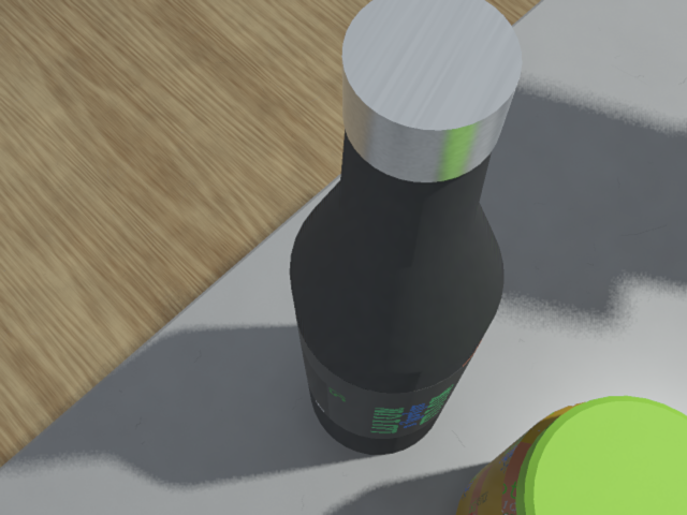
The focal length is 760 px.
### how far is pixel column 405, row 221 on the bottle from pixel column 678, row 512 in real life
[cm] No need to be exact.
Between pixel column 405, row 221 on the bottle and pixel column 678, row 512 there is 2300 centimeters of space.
It looks closer to 11 centimeters, so I'd double-check that 2300 centimeters.

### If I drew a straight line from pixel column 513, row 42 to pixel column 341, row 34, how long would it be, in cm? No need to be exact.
approx. 110 centimeters

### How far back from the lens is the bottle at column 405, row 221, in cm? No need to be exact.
approx. 15 centimeters

